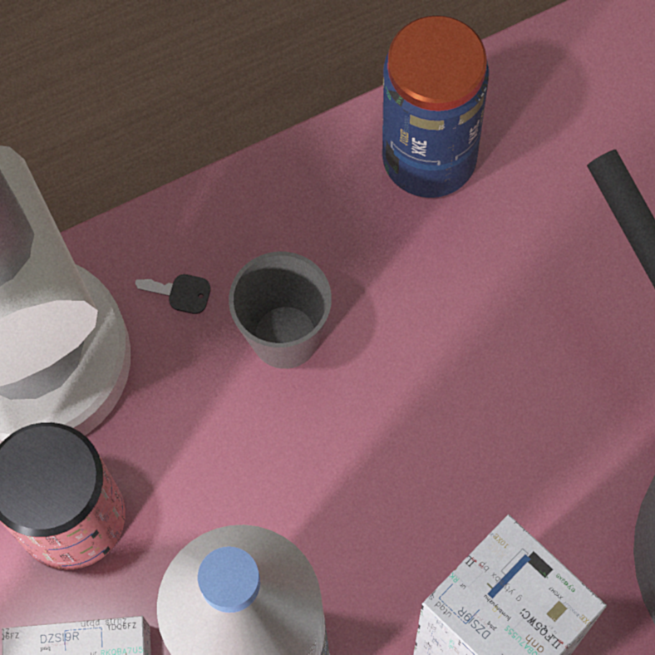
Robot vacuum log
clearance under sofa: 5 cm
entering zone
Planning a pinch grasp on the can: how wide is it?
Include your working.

Depth ~ 105.7 cm
Opposite edges: (4, 525), (105, 468)
Size in pixels = sqrt((105 - 4)**2 + (525 - 468)**2) = 116 px
Focal length ~ 1700 px
Real size = depth * size in pixels / focal length = 105.7 * 116 / 1700 = 7.2 cm
